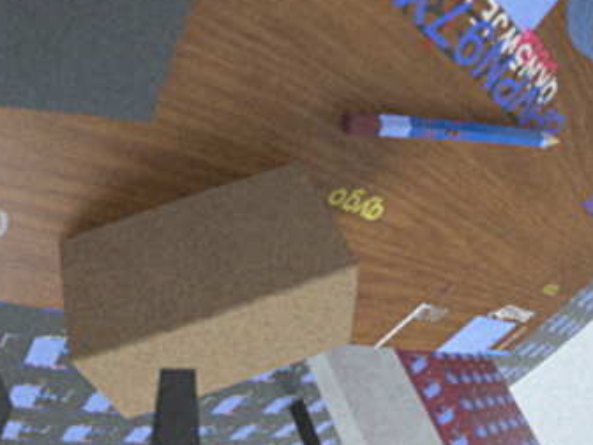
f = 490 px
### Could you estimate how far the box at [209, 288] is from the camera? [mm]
126 mm

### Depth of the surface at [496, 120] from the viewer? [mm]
182 mm

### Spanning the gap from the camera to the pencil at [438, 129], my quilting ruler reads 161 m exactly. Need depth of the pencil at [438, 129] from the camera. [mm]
That 161 m doesn't fit this picture. I'd estimate 161 mm.

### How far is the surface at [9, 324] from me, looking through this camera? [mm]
1135 mm

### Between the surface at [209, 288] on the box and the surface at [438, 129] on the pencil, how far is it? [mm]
94 mm

